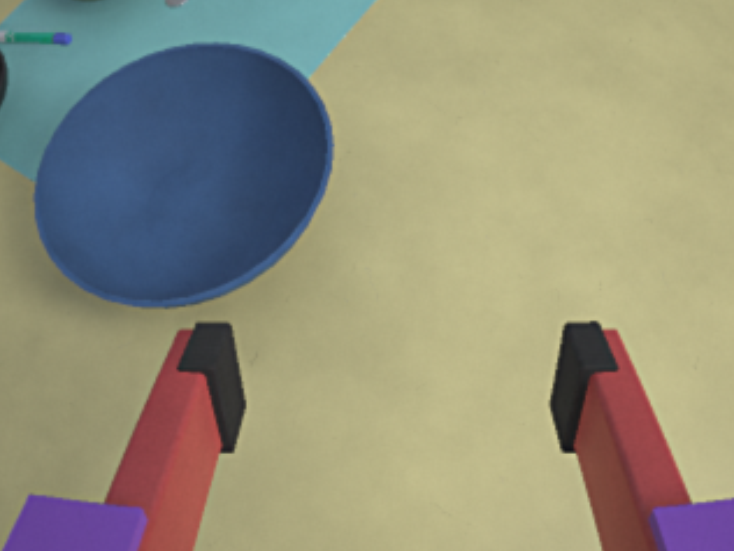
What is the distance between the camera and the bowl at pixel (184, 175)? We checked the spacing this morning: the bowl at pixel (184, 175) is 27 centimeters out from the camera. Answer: 27 centimeters.
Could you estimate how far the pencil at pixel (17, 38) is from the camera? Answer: About 31.3 centimeters.
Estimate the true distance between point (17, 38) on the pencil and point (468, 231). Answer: About 27.2 centimeters.
